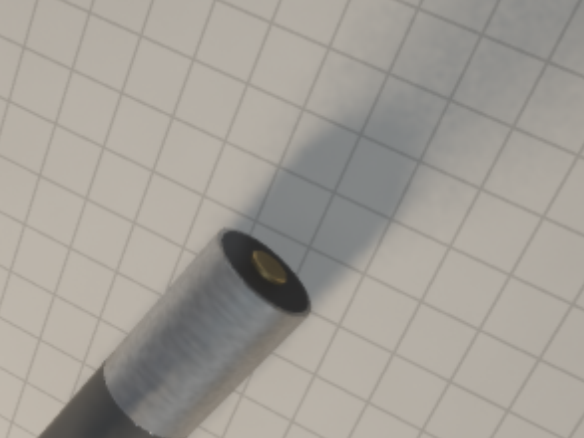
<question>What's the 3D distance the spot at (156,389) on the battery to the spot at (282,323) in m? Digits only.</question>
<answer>0.025</answer>
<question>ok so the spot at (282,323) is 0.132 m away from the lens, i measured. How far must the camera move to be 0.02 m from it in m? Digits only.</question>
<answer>0.112</answer>
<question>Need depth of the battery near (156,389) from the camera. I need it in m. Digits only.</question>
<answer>0.136</answer>
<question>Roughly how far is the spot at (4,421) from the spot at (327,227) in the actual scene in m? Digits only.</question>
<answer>0.084</answer>
